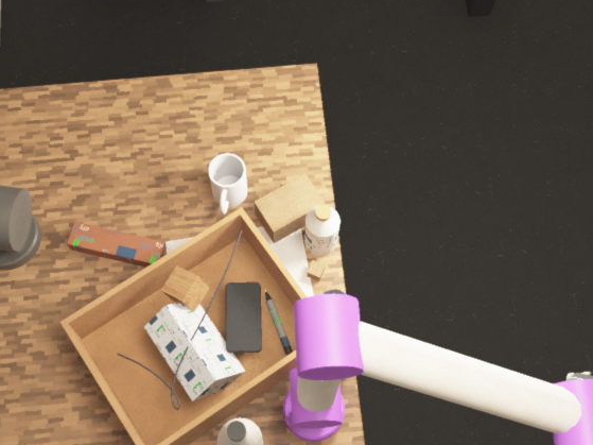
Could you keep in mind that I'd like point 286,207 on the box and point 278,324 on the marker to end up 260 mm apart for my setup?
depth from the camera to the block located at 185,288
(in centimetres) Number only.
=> 167
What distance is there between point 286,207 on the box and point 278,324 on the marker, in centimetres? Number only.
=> 23
